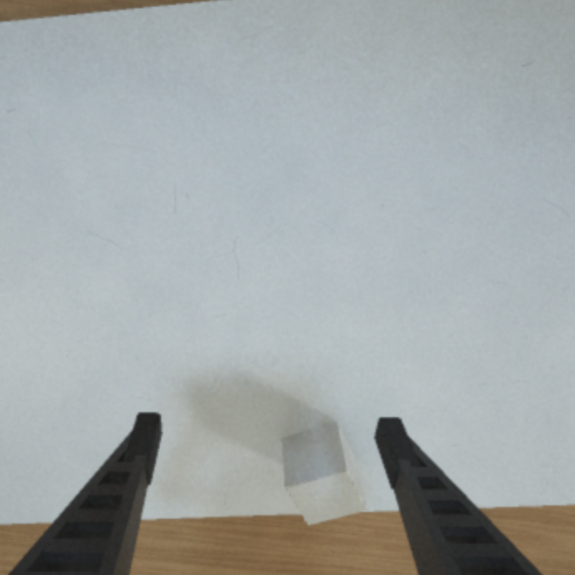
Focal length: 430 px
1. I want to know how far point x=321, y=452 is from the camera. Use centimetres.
22.7
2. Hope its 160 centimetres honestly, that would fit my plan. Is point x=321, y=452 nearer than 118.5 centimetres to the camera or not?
Yes.
